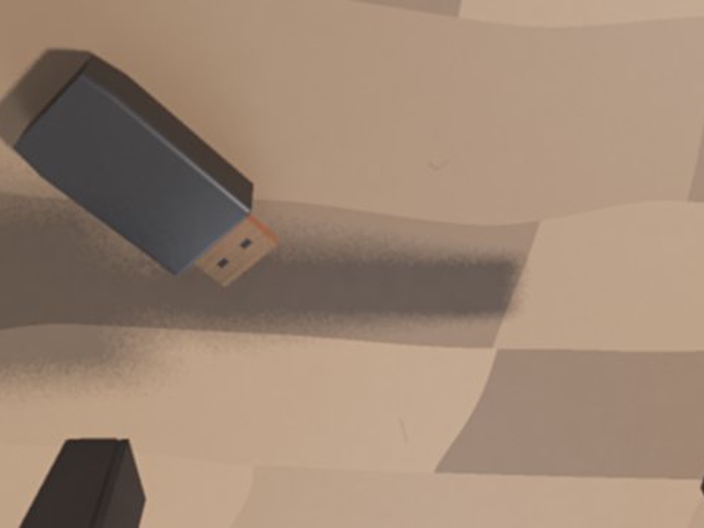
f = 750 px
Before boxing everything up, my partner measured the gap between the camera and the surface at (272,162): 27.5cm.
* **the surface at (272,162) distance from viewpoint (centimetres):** 27.5
